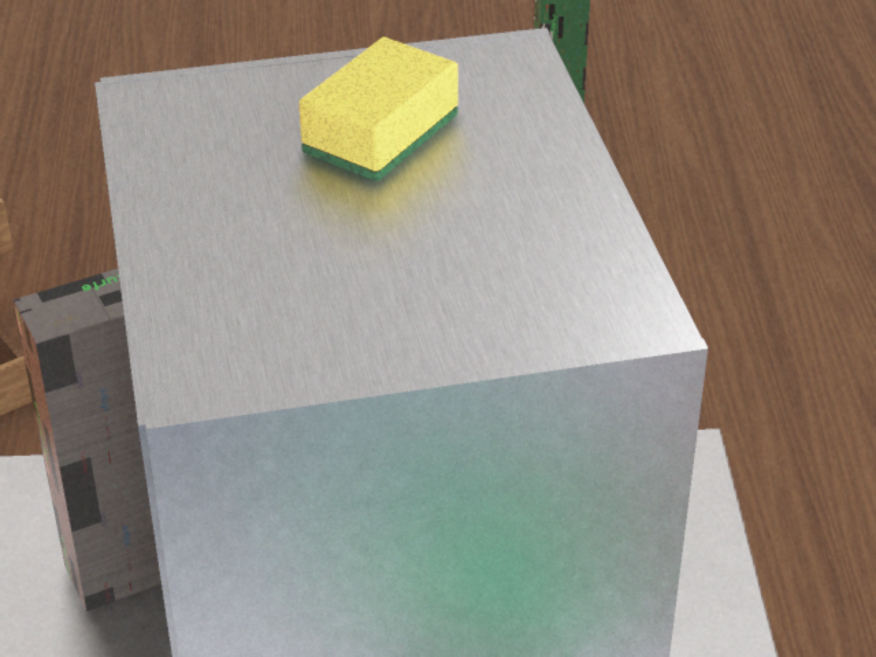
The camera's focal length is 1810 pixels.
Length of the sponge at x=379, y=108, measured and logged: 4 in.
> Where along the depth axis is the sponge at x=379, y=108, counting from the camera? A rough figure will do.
43 in.
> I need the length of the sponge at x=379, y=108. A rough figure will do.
4 in.
